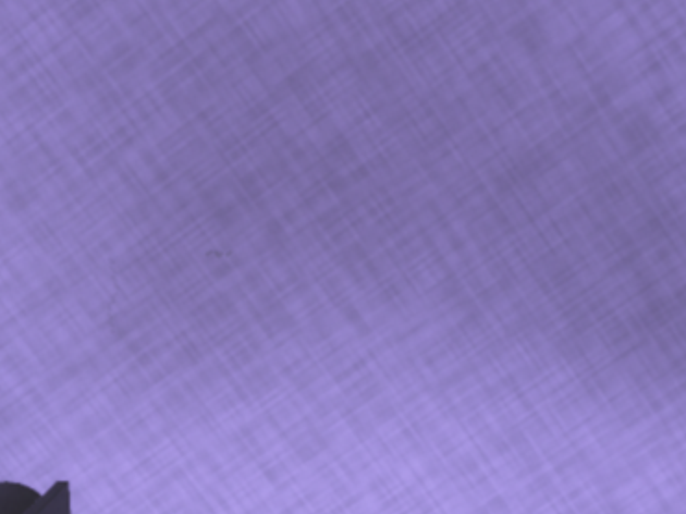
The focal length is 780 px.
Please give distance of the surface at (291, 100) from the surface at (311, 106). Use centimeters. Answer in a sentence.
The vector from the surface at (291, 100) to the surface at (311, 106) has a length of 0.4 cm.
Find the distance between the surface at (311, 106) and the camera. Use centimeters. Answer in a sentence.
Along the camera's viewing axis, the surface at (311, 106) is 14.5 cm out.
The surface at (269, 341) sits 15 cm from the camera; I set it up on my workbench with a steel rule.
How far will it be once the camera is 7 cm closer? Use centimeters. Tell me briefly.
That would be 8 cm.
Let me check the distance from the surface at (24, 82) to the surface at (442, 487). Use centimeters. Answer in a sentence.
A string stretched from the surface at (24, 82) to the surface at (442, 487) would measure 10.9 cm.
